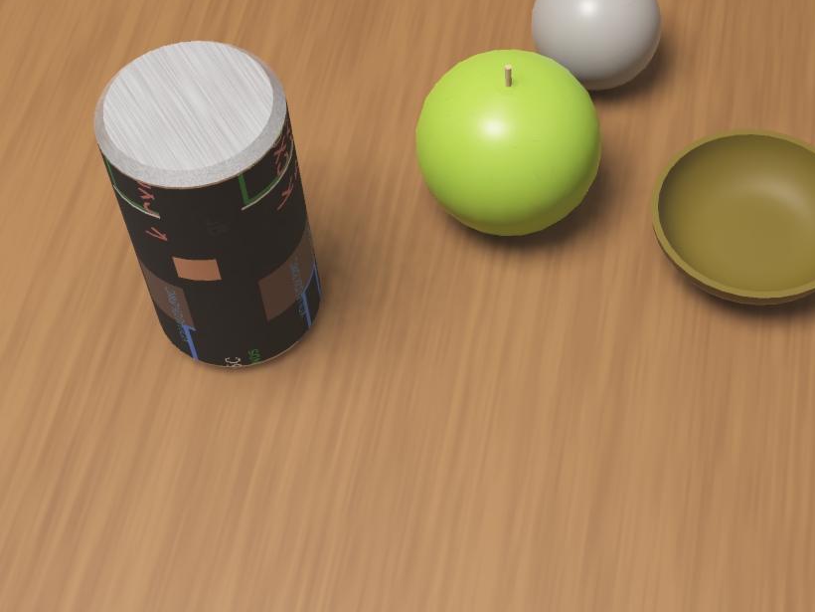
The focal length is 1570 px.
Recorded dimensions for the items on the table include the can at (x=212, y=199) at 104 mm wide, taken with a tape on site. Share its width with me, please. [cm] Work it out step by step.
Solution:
True size: about 10.4 cm, as given
So the width is 10.4 cm.
